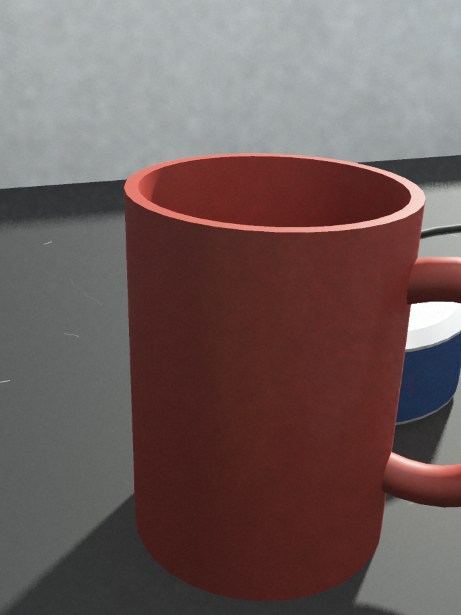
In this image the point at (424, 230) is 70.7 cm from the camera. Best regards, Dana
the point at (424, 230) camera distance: 70.7 cm.
